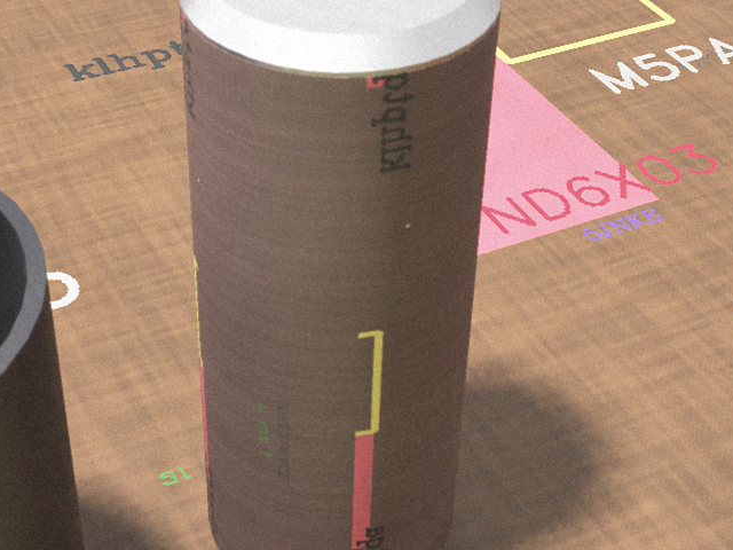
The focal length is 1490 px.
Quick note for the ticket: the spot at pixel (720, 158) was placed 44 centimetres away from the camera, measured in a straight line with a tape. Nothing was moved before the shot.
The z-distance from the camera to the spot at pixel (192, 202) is 26.1 centimetres.
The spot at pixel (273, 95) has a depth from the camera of 22.8 centimetres.
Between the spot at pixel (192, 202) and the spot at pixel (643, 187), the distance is 20 centimetres.
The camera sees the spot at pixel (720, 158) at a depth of 44 centimetres.
